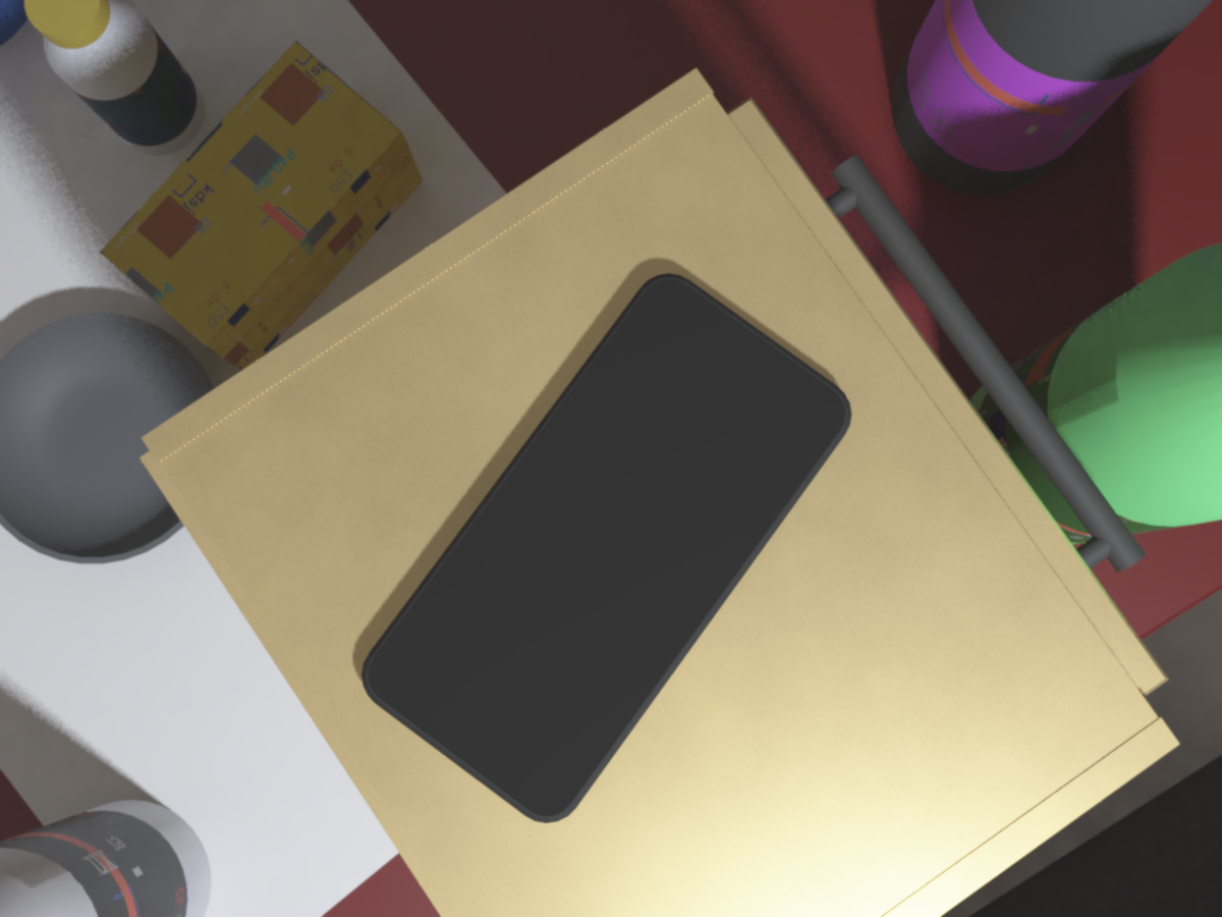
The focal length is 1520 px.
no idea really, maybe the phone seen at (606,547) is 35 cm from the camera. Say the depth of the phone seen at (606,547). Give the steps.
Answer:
Physical size ≈ 14.5 cm
Opposite edges: (451, 759), (761, 332)
Size in the image = √((761 - 451)² + (759 - 332)²) = 528 px
Depth = focal length × physical size / size in the image = 1520 × 14.5 / 528 = 41.7 cm
